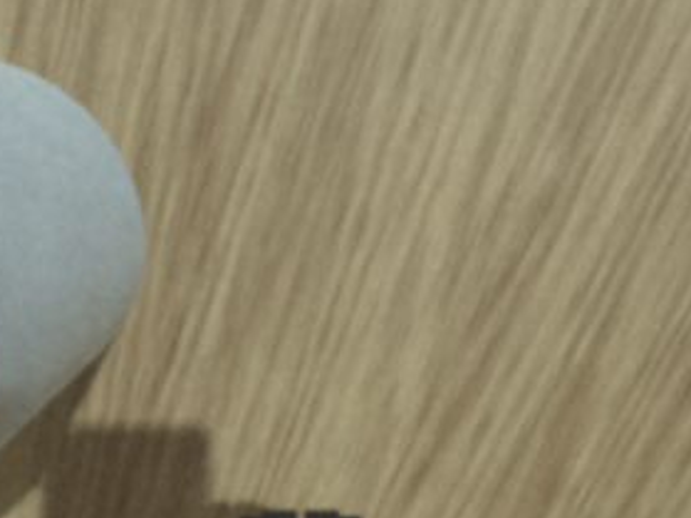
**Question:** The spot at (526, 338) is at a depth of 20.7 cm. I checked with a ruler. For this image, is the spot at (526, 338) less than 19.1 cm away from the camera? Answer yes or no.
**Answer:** No.

